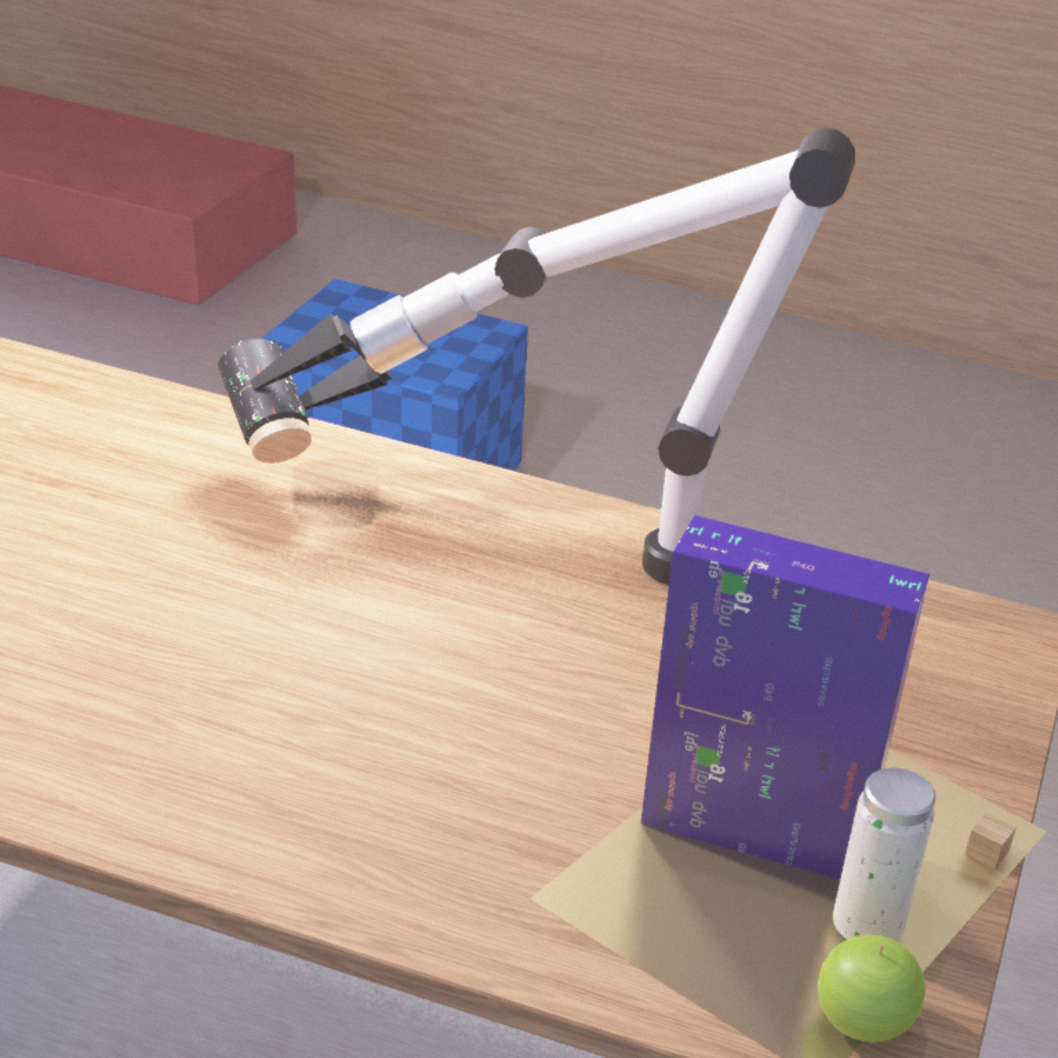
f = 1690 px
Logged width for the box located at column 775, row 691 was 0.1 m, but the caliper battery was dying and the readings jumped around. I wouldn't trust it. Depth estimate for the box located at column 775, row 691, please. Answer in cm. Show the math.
Real size ≈ 19.3 cm
Opposite edges: (658, 670), (893, 729)
Size in pixels = sqrt((893 - 658)^2 + (729 - 670)^2) = 242 px
Depth = focal length * real size / size in pixels = 1690 * 19.3 / 242 = 134.8 cm
